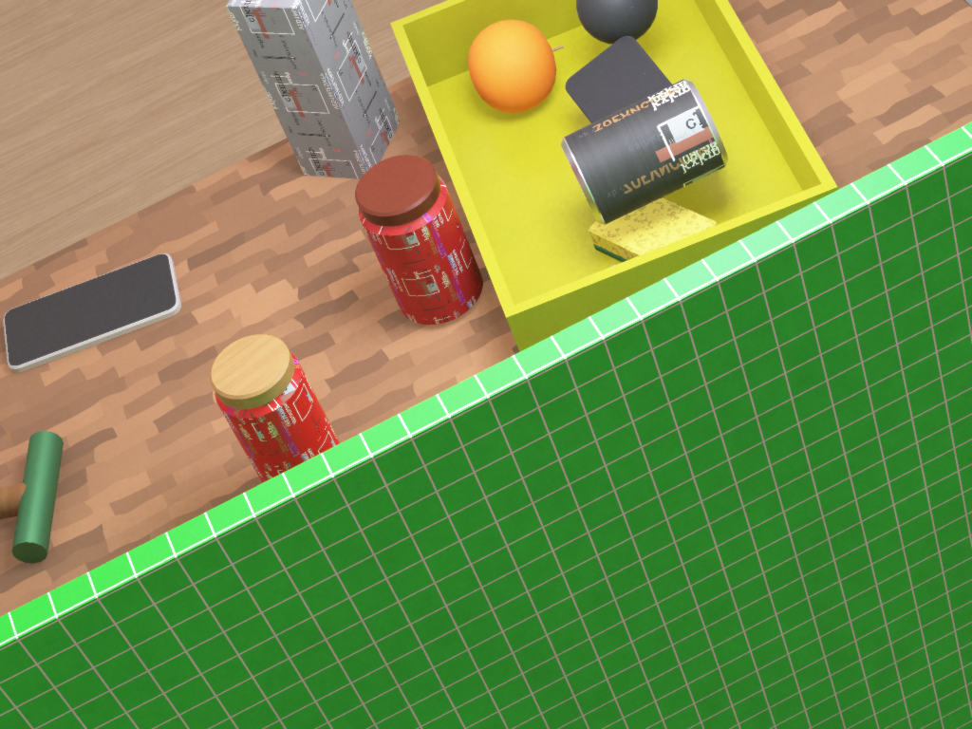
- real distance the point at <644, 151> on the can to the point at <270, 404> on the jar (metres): 0.3
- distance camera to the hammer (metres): 1.7
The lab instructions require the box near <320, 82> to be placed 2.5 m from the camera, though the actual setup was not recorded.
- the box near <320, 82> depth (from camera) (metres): 1.8
